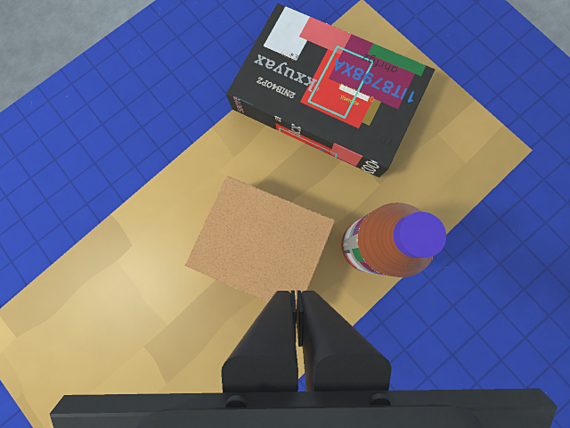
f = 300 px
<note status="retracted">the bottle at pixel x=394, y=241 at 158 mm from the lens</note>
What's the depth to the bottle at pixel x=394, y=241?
211 mm
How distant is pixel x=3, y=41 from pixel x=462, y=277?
1691 mm
